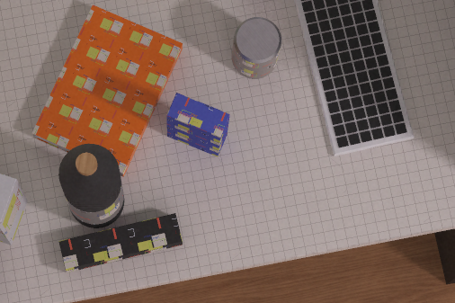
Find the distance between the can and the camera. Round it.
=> Somewhere near 2.6 m.
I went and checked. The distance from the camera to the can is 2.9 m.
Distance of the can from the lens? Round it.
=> From what you told me, 2.9 m.
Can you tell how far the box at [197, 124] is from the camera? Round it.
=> The depth is 2.8 m.
